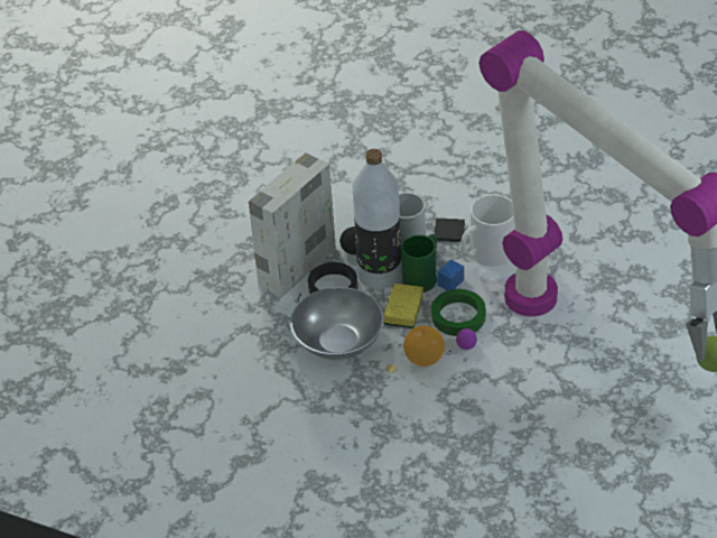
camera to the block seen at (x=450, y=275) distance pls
roughly 11.3 ft
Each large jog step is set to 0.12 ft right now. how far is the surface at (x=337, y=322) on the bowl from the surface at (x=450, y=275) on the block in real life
roughly 0.8 ft
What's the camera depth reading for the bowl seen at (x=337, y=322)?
roughly 11.2 ft
